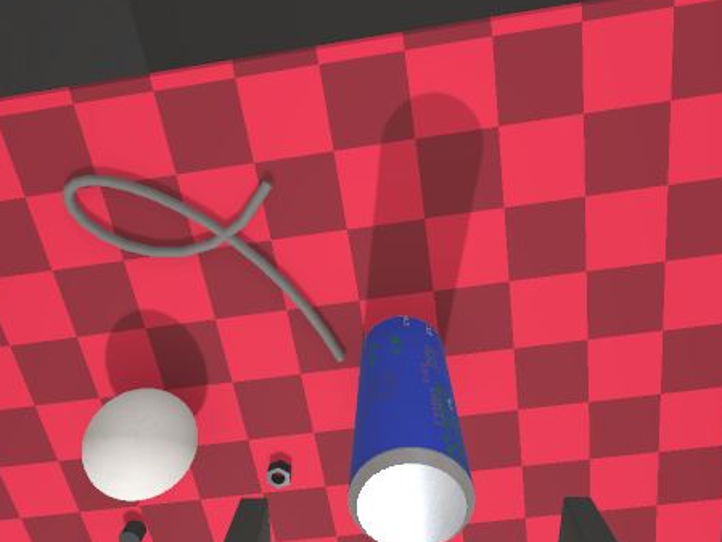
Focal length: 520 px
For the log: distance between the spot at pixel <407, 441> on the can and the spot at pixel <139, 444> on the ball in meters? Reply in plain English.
Straight-line distance, the spot at pixel <407, 441> on the can to the spot at pixel <139, 444> on the ball: 0.174 m.

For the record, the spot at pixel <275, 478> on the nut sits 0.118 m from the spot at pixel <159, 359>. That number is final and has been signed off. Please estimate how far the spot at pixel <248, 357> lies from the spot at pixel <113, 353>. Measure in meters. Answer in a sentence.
As the crow flies, the spot at pixel <248, 357> to the spot at pixel <113, 353> is 0.09 m.

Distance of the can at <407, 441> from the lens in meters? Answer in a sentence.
The distance between the lens and the can at <407, 441> is 0.213 m.

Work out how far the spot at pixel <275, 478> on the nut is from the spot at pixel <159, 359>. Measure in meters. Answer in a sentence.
Taking depth into account, the spot at pixel <275, 478> on the nut and the spot at pixel <159, 359> are 0.118 m apart.

